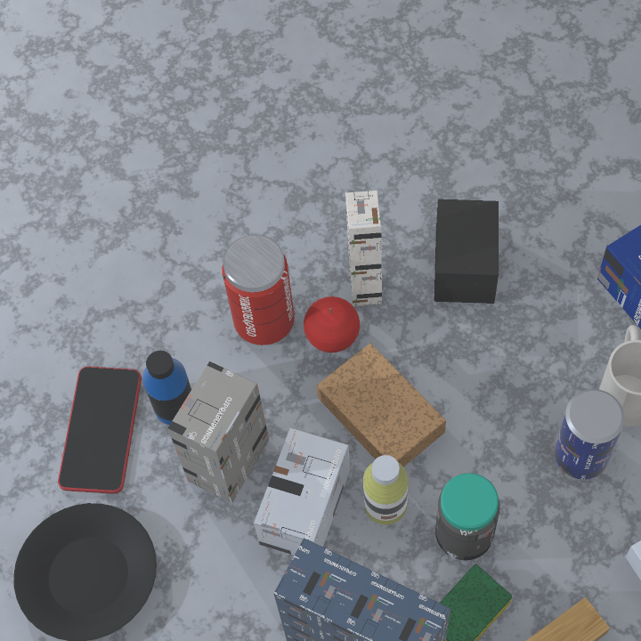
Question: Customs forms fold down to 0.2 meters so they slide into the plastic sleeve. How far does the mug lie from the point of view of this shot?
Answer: Around 1.64 meters.

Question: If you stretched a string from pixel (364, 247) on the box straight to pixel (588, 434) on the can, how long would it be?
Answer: Around 0.34 meters.

